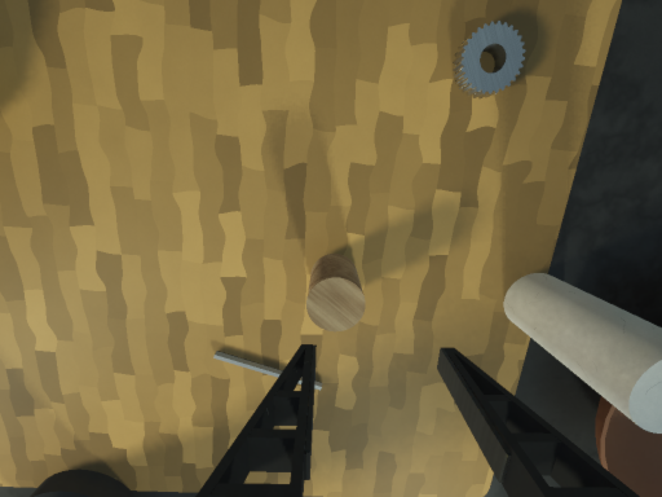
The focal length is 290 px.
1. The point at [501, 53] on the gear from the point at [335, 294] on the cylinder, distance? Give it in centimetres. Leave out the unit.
15.9
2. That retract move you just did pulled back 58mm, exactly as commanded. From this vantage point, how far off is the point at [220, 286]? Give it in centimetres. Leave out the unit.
20
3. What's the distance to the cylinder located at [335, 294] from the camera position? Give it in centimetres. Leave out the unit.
15.3
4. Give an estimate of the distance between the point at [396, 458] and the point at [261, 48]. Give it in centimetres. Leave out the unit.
31.4
